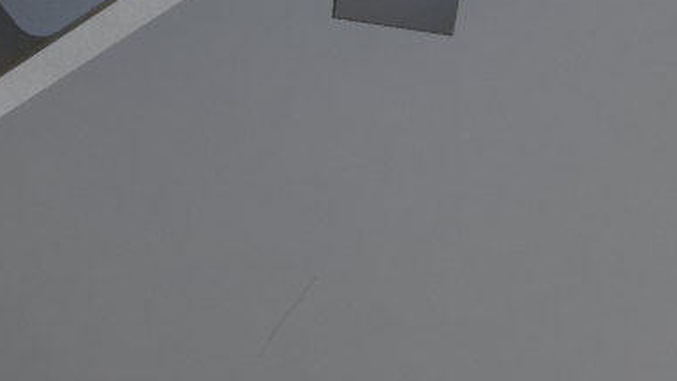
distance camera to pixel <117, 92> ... 0.343 meters
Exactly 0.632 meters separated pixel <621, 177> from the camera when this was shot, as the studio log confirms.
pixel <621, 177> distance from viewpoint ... 0.632 meters
